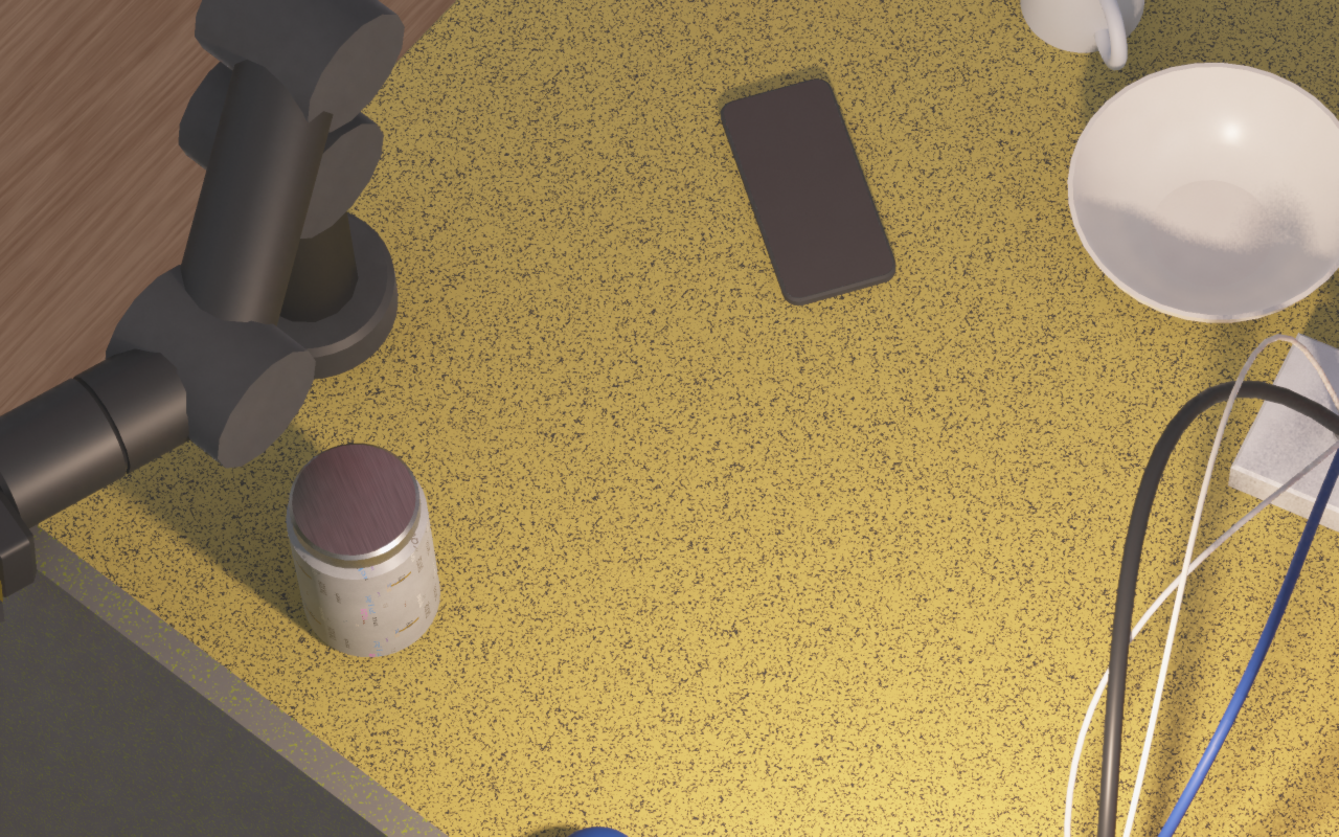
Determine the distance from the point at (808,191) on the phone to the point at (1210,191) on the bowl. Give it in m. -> 0.24
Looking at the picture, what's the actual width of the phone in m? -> 0.07
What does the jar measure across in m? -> 0.08
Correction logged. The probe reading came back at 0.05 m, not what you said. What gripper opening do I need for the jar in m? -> 0.05
